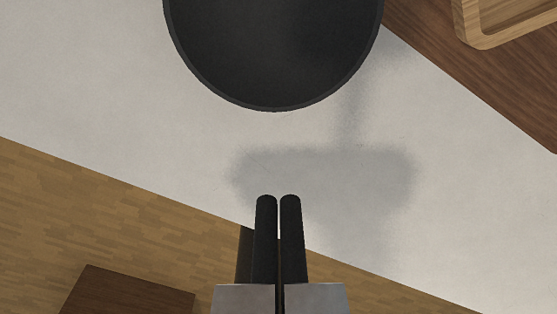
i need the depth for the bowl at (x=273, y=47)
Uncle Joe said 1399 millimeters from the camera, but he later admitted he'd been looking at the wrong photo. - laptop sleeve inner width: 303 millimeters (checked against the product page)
173 millimeters
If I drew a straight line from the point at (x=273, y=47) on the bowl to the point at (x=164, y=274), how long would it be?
1566 millimeters
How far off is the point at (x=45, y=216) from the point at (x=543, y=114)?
1564 millimeters
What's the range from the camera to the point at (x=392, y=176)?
235 millimeters
